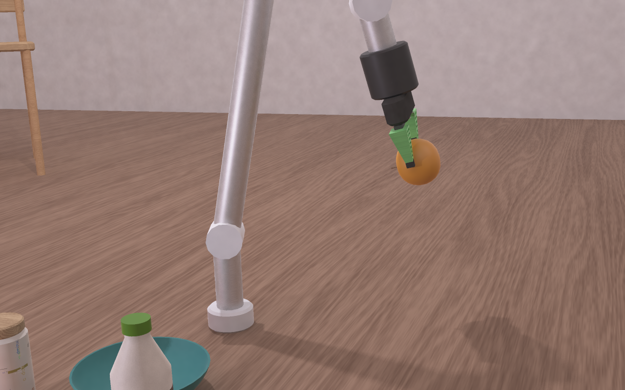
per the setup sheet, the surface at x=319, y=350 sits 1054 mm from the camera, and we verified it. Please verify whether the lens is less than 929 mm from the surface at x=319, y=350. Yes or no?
no
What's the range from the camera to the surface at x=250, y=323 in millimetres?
roughly 1137 mm
